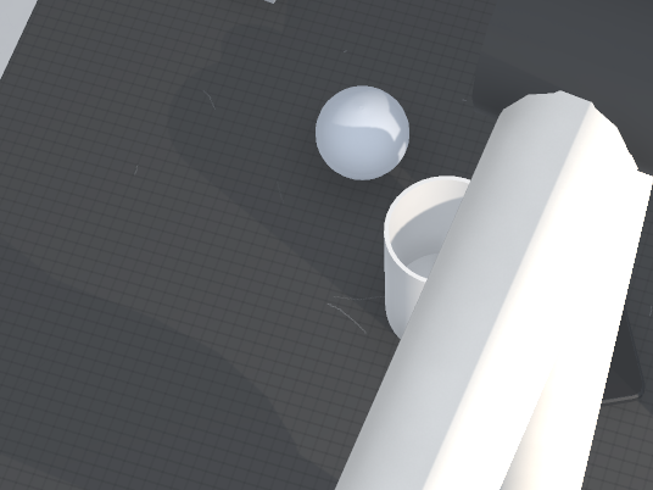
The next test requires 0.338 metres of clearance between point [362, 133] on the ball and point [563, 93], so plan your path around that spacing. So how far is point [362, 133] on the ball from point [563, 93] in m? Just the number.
0.642
